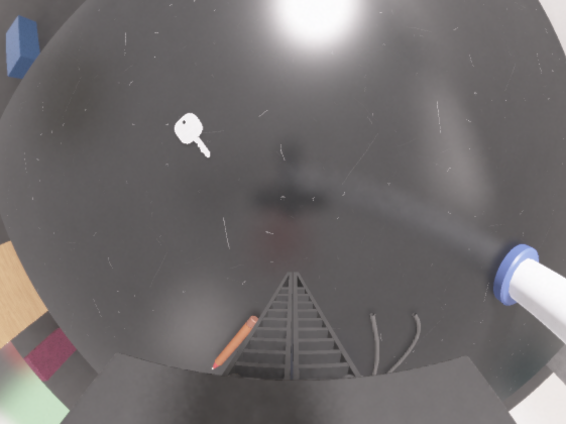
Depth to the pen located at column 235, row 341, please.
0.259 meters

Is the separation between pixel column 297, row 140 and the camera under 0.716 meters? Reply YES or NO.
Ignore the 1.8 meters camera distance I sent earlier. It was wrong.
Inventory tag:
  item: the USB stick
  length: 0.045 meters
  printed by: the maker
YES

